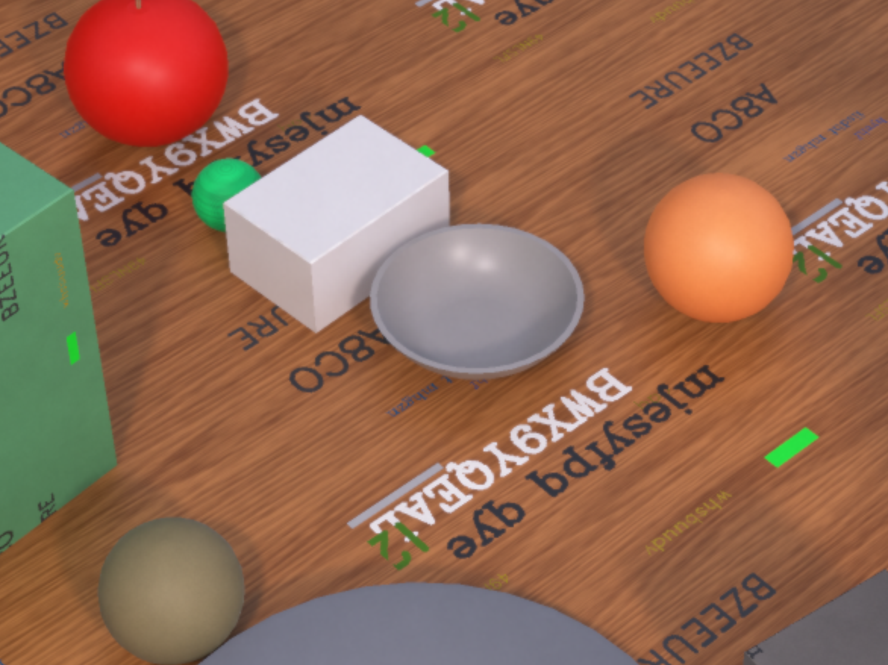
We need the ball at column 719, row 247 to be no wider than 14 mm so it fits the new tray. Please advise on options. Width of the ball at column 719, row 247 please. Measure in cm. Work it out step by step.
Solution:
Depth ~ 105.5 cm
Edges: (666, 300), (771, 195)
Size in pixels = sqrt((771 - 666)**2 + (300 - 195)**2) = 148 px
Focal length ~ 2410 px
Real size = depth * size in pixels / focal length = 105.5 * 148 / 2410 = 6.5 cm
